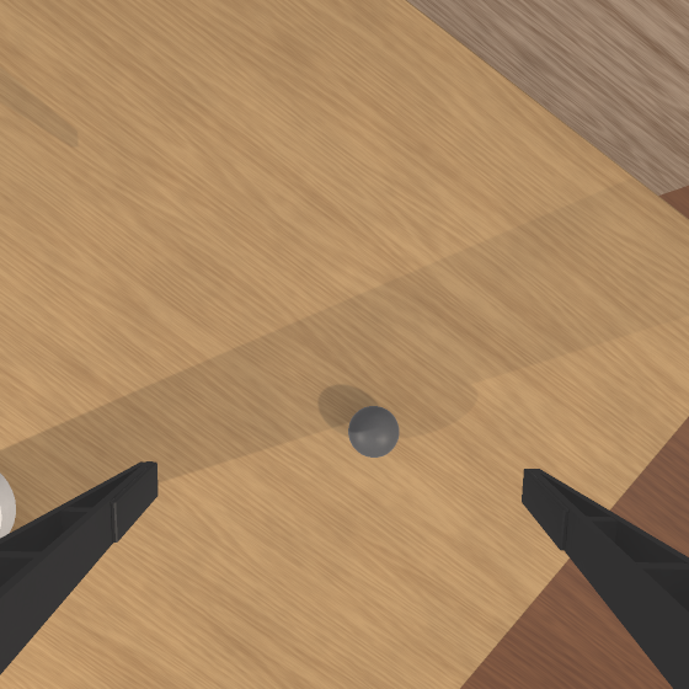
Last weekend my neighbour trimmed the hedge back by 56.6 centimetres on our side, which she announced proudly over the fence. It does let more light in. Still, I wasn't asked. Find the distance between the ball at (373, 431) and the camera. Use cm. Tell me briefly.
36.2 centimetres or so.
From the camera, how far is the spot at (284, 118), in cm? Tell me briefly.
Approximately 38.1 centimetres.
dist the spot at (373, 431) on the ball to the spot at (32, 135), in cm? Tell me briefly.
It comes to 37.2 centimetres.
